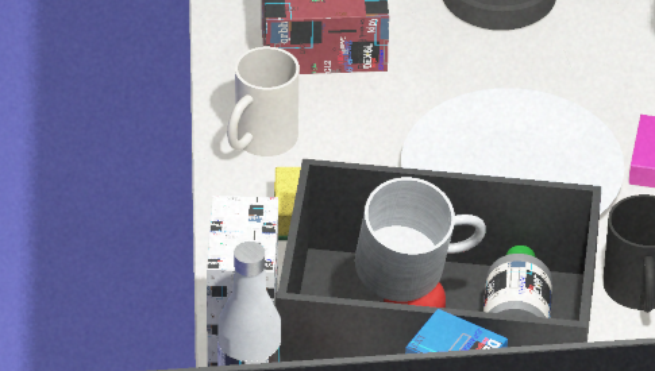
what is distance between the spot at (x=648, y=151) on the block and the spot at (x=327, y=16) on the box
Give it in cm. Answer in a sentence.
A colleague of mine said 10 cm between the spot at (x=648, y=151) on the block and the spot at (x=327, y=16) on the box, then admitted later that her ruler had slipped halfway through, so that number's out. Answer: My estimate is 37 cm.
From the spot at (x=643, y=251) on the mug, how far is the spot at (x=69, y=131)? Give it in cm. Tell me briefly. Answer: Around 144 cm.
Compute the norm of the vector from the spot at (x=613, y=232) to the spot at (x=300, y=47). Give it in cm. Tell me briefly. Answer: Roughly 46 cm in a straight line.
